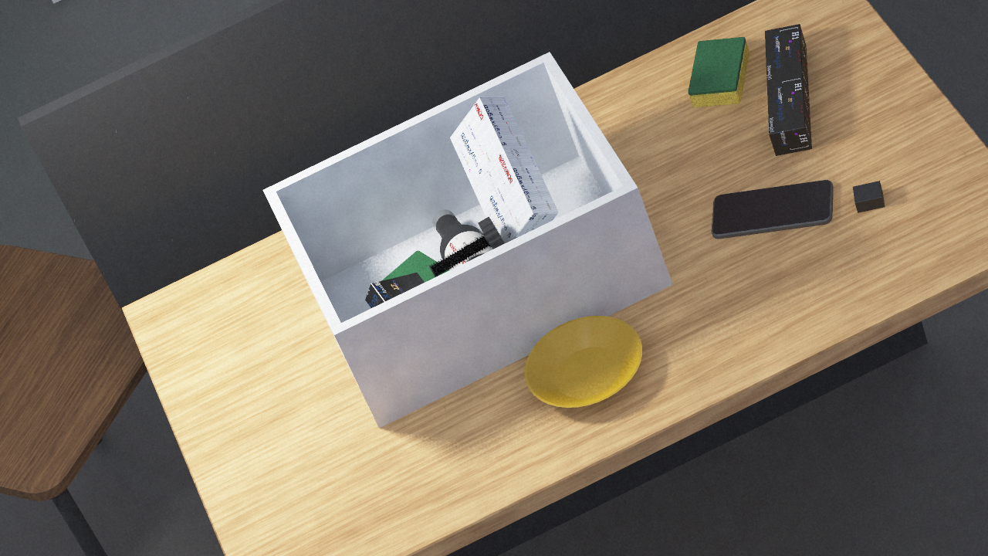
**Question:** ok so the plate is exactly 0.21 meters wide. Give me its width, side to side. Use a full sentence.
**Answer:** Edge to edge, the plate spans 0.21 meters.

